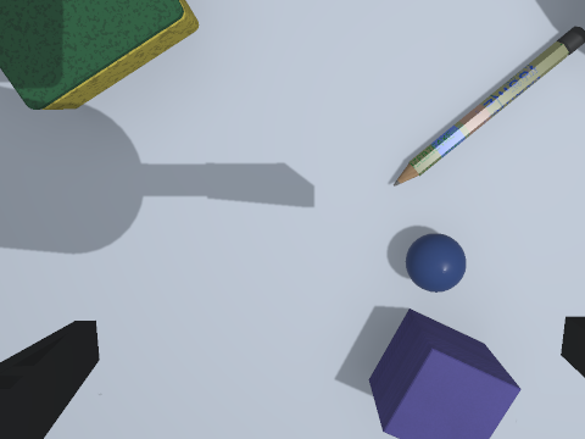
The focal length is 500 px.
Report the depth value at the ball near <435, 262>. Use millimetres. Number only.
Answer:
222
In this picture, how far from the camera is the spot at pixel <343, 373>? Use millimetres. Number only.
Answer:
263
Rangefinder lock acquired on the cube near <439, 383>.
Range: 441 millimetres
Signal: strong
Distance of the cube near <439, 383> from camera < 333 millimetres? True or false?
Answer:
false
